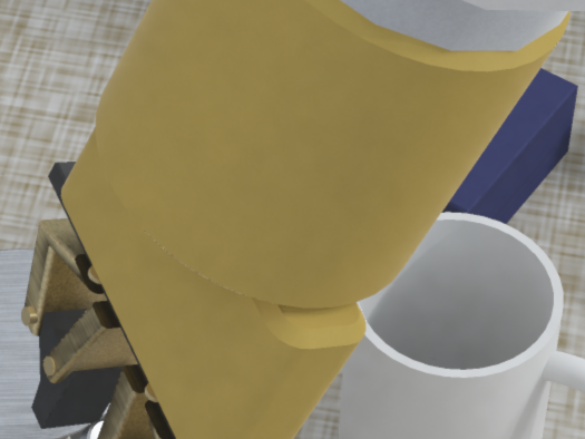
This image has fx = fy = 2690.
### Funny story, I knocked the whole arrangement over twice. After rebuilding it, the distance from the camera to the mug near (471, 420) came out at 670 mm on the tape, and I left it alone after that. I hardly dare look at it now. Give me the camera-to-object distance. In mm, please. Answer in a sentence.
Measured from the camera, the mug near (471, 420) is 670 mm away.

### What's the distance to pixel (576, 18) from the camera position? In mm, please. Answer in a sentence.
Pixel (576, 18) has a depth from the camera of 836 mm.

